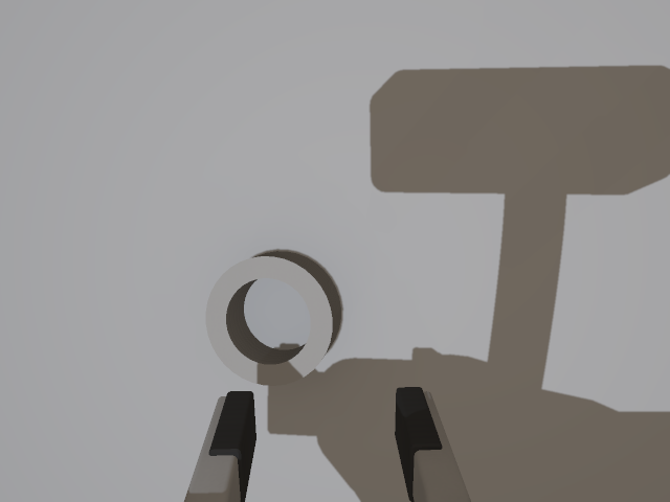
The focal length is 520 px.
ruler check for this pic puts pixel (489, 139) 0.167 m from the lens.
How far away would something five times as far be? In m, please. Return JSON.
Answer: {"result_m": 0.835}
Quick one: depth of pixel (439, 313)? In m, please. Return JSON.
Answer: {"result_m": 0.175}
